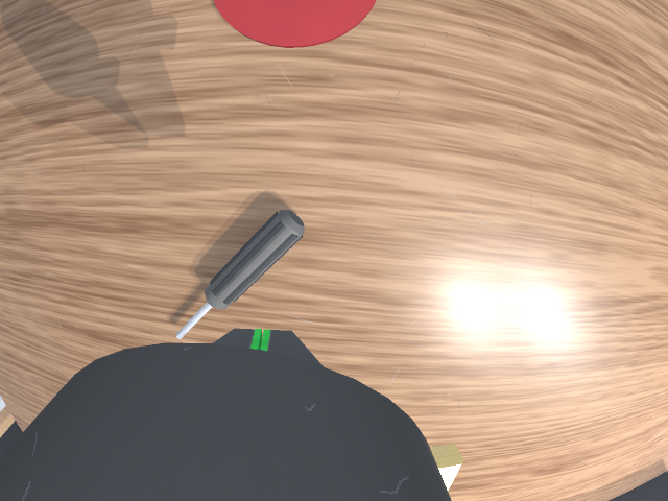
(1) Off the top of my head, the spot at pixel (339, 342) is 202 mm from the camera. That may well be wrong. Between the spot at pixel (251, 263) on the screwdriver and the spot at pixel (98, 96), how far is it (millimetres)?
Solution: approx 150 mm
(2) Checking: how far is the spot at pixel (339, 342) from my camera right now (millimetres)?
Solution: I'd say 222 mm.
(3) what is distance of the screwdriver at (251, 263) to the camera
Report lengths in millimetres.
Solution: Depth: 180 mm.
